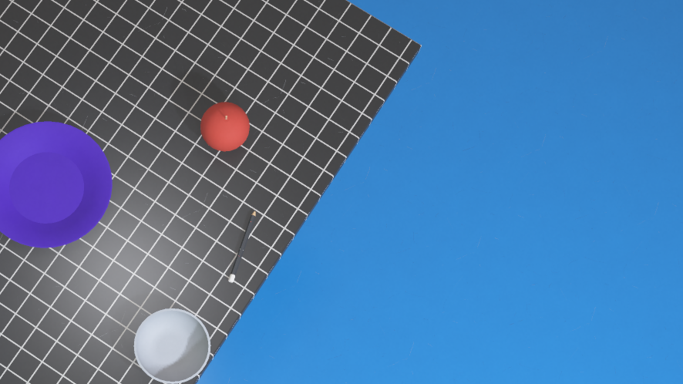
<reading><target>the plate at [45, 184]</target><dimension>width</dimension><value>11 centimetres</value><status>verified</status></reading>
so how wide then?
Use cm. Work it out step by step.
Real size: about 11.0 cm (from the question)
So the width is 11.0 cm.
